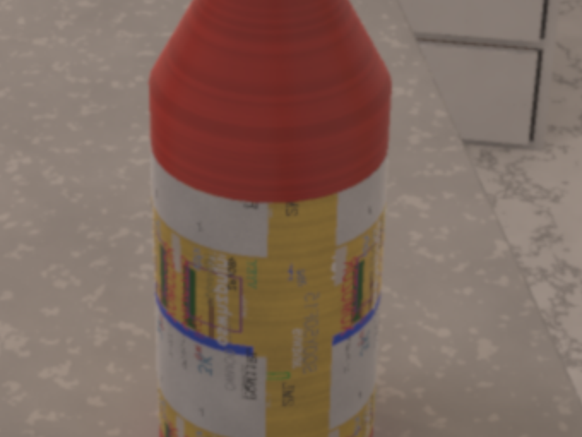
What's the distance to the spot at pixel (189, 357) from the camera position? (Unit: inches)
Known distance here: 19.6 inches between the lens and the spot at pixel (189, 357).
19.6
